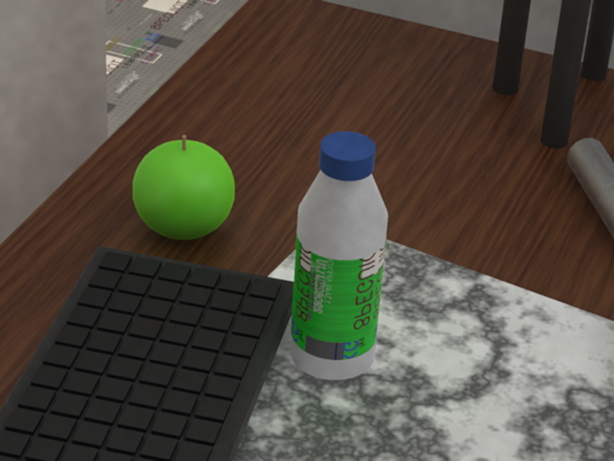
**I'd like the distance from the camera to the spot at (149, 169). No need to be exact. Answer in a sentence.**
The camera sees the spot at (149, 169) at a depth of 103 centimetres.

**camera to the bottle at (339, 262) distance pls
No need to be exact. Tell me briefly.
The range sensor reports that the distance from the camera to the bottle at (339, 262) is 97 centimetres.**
The depth at the bottle at (339, 262) is 97 centimetres.

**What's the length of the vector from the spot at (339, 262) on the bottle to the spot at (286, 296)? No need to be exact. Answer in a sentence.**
The 3D distance between the spot at (339, 262) on the bottle and the spot at (286, 296) comes to 10 centimetres.

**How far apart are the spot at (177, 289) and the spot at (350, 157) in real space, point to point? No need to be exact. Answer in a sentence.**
Taking depth into account, the spot at (177, 289) and the spot at (350, 157) are 18 centimetres apart.

